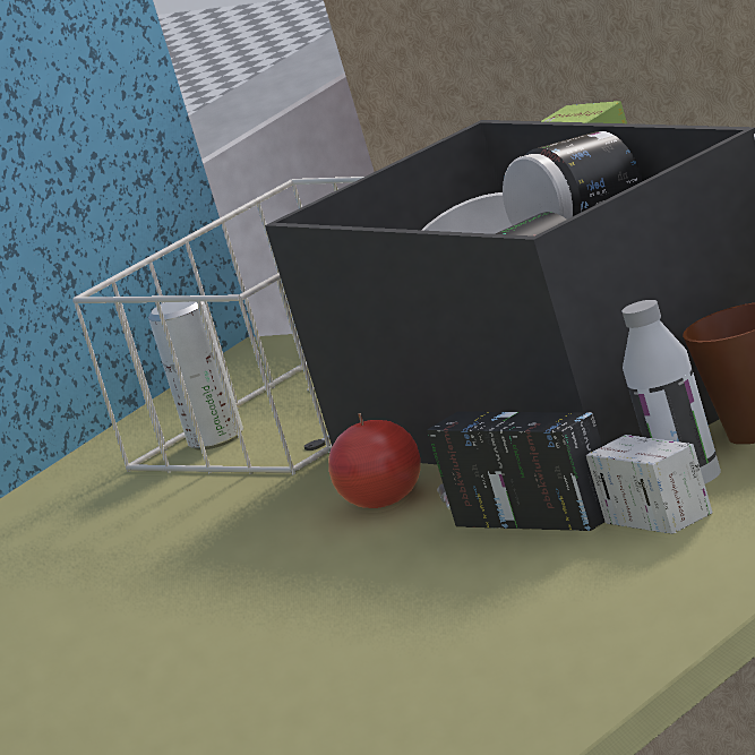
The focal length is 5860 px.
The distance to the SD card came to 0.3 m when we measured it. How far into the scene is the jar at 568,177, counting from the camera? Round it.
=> Around 5.1 m.
